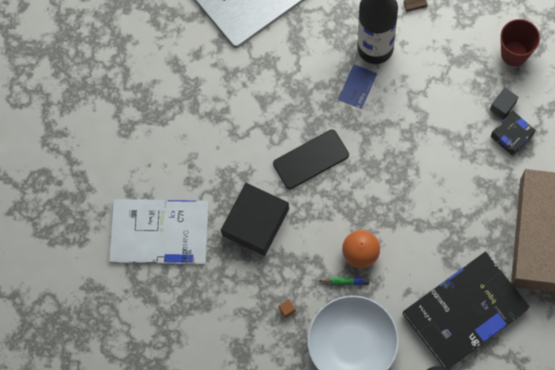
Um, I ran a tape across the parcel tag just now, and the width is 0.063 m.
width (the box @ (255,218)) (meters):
0.1
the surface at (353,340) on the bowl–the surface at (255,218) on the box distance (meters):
0.3
